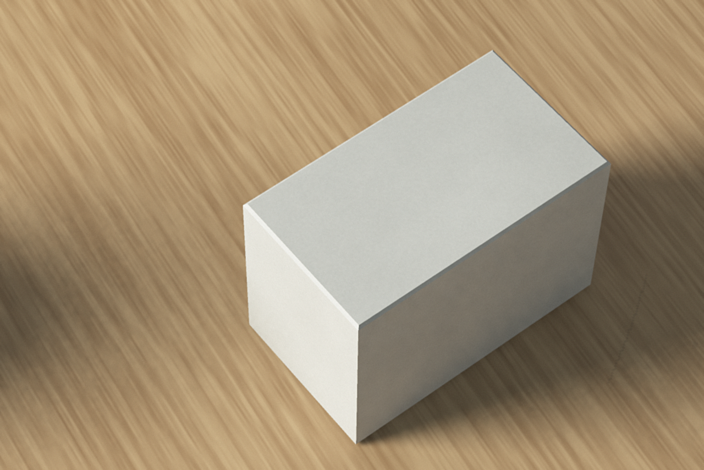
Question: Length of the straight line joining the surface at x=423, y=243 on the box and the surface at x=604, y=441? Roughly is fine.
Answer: 8 cm

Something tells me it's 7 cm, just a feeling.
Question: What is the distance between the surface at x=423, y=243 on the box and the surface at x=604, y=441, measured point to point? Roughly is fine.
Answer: 8 cm

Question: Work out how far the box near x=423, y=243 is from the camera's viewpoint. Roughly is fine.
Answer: 58 cm

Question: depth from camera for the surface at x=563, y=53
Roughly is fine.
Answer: 69 cm

